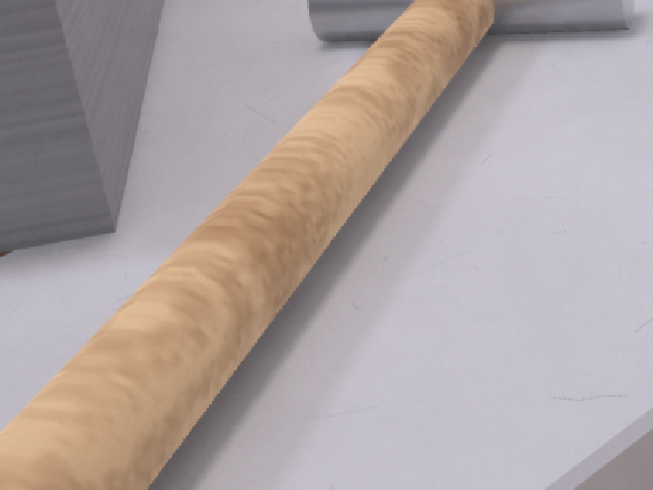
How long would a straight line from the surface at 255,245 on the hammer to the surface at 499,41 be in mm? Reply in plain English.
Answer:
The vector from the surface at 255,245 on the hammer to the surface at 499,41 has a length of 193 mm.
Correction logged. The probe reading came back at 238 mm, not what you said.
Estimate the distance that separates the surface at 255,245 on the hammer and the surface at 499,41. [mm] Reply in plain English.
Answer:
A straight line from the surface at 255,245 on the hammer to the surface at 499,41 would be 238 mm long.
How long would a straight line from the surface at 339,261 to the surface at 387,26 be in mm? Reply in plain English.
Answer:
From the surface at 339,261 to the surface at 387,26 it is 198 mm.
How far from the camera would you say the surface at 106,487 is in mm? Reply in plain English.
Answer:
In camera coordinates, the surface at 106,487 has a depth of 239 mm.
